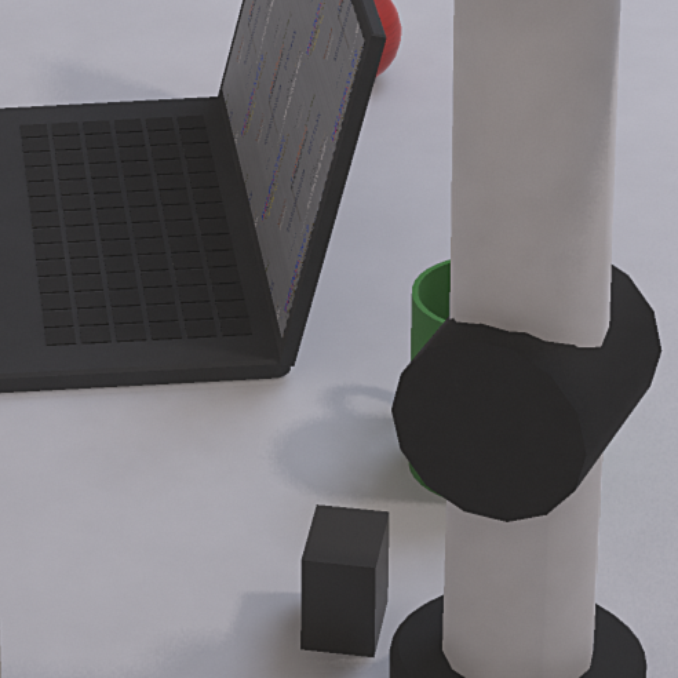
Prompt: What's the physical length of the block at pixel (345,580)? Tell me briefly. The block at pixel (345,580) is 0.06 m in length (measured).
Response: 0.06 m, as you mentioned.

